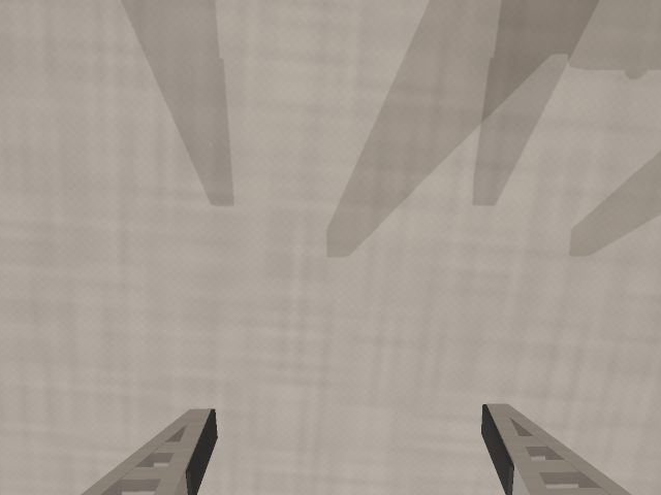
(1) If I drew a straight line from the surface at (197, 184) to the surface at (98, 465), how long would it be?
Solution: 92 millimetres
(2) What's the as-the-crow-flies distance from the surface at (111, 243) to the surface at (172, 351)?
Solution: 34 millimetres
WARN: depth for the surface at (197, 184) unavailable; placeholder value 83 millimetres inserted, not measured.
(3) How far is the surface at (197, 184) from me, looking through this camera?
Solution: 148 millimetres
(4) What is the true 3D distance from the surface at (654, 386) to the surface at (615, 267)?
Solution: 39 millimetres
